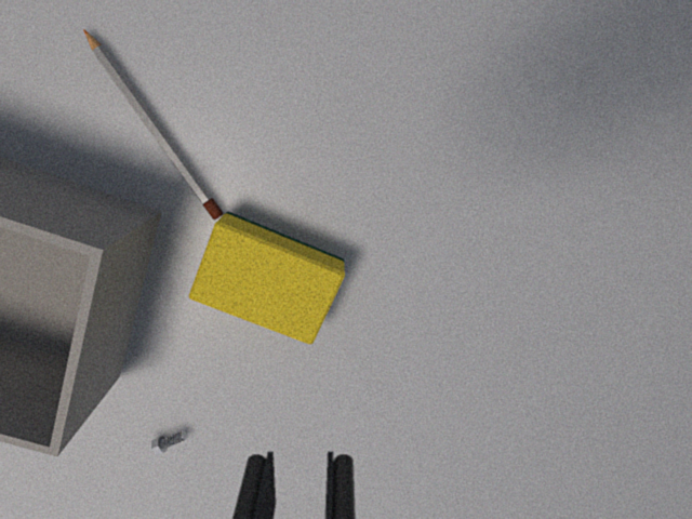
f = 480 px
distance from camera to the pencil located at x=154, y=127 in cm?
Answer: 30.6 centimeters.
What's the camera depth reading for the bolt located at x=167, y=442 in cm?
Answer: 38.3 centimeters.
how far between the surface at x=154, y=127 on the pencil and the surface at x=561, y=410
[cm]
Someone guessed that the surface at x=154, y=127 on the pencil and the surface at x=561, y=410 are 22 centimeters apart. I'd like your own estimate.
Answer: 37.3 centimeters.
